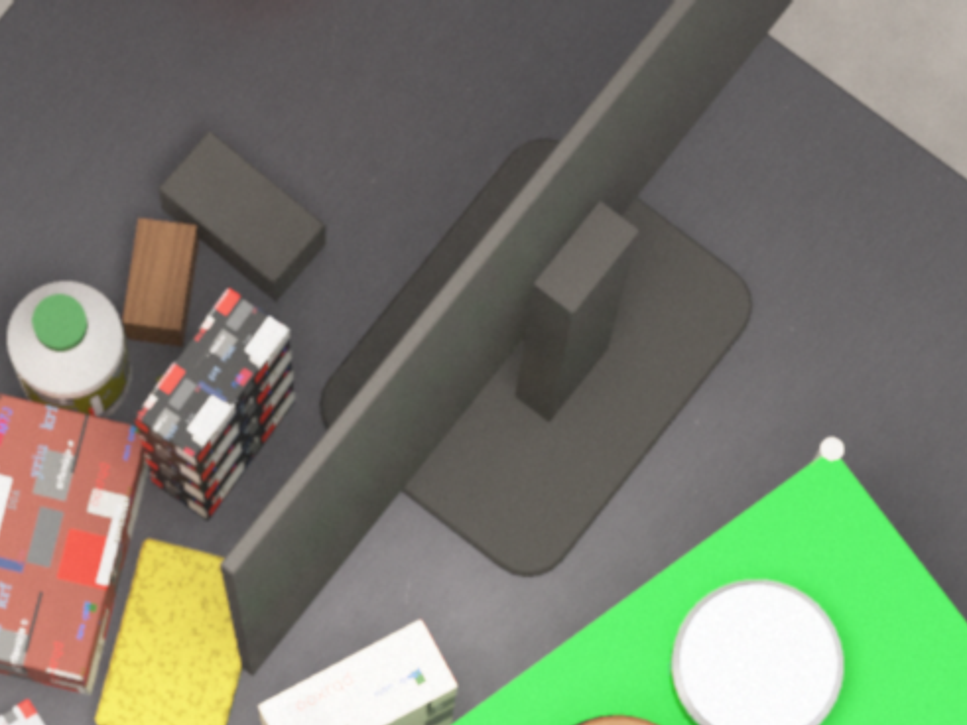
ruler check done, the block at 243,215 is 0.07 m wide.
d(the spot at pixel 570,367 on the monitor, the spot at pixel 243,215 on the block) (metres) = 0.3
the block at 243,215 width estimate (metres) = 0.07
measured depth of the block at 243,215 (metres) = 3.1
